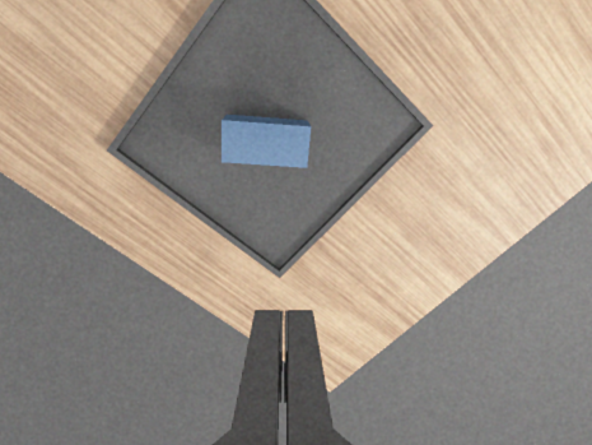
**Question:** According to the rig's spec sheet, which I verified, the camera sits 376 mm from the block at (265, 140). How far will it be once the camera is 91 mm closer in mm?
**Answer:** It works out to 285 mm.

